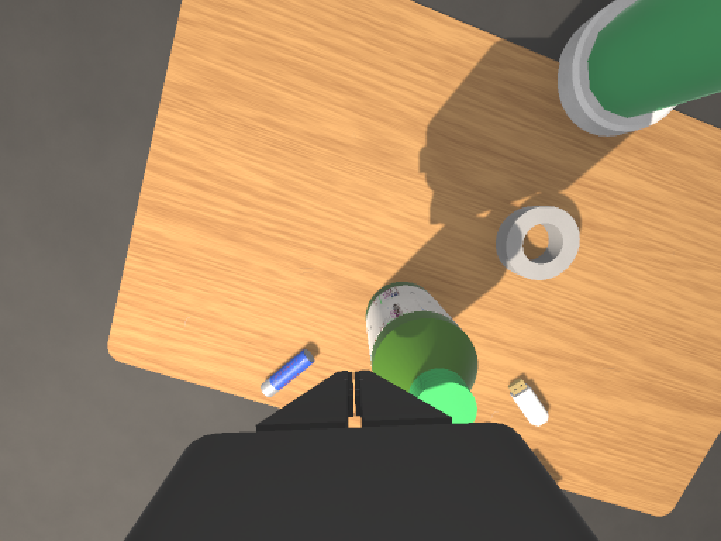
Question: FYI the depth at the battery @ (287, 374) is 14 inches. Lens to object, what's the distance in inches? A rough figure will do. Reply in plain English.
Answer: Seen from the camera, the battery @ (287, 374) lies at a depth of 14 inches.

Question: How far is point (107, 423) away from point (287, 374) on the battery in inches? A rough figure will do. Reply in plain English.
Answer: In the real scene, point (287, 374) on the battery and point (107, 423) are separated by 9 inches, point to point.

